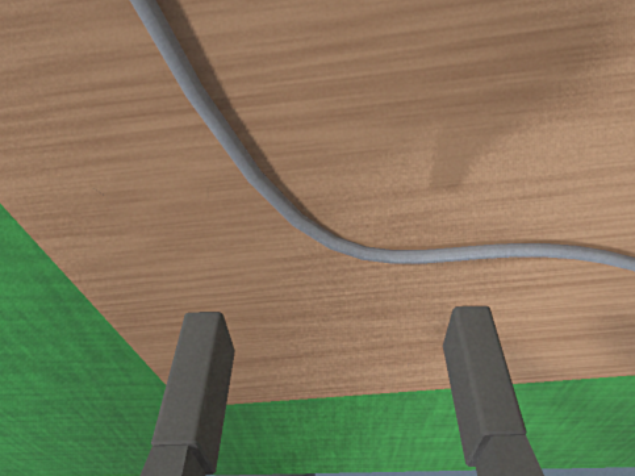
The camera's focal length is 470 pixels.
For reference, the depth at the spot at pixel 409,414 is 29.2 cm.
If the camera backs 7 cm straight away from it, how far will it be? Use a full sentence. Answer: That comes to 36.2 cm.
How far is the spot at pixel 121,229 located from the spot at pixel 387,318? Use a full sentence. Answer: Measured in 3D, the distance from the spot at pixel 121,229 to the spot at pixel 387,318 is 11.6 cm.
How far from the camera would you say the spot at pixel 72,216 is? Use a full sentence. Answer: Measured from the camera, the spot at pixel 72,216 is 16.6 cm away.
